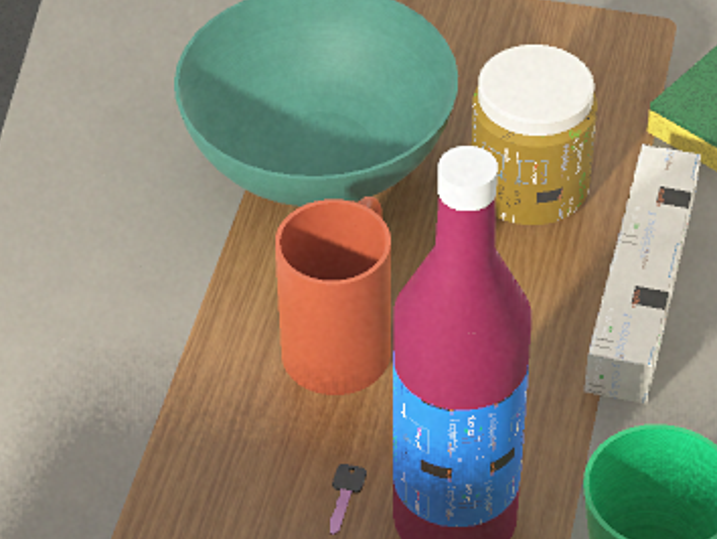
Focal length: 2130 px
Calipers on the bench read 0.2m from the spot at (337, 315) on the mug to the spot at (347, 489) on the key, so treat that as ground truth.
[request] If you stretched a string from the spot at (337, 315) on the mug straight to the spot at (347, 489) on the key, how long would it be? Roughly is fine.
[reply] 0.2m.
